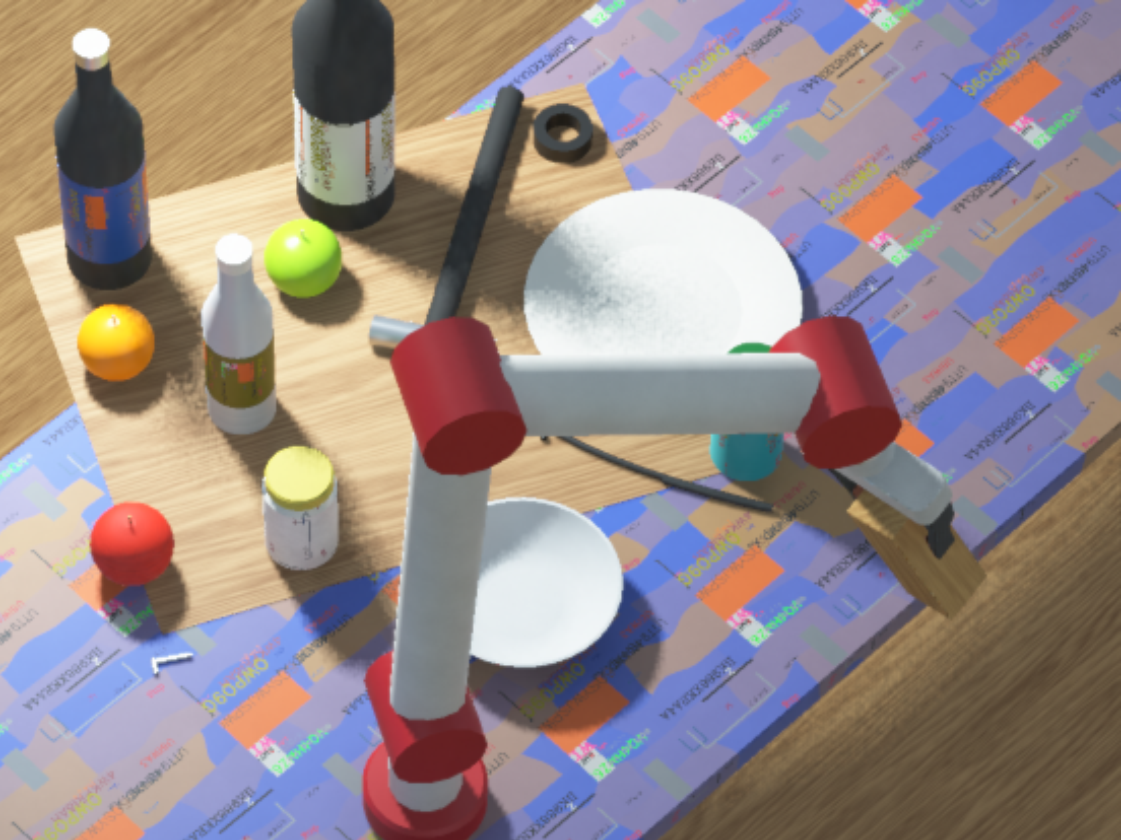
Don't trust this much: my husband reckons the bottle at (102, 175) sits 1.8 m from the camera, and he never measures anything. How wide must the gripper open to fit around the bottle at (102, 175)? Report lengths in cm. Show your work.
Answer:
Distance from the camera ≈ 417.3 cm
Opposite edges: (56, 162), (143, 156)
Size in the image = √((143 - 56)² + (162 - 156)²) = 87 px
Focal length ≈ 4880 px
Actual size = distance from the camera × size in the image / focal length = 417.3 × 87 / 4880 = 7.4 cm
